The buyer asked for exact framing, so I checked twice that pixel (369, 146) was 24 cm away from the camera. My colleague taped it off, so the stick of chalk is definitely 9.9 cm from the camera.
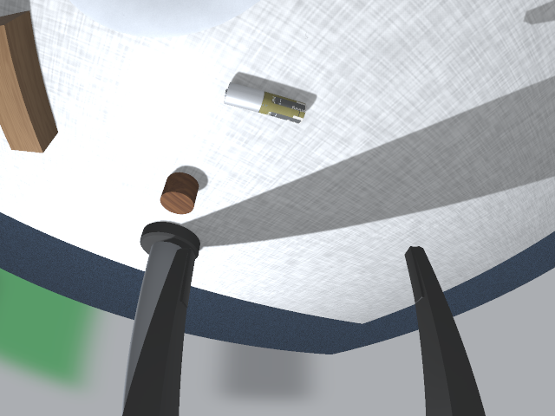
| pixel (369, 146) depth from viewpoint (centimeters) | 24 |
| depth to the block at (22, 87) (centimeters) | 15 |
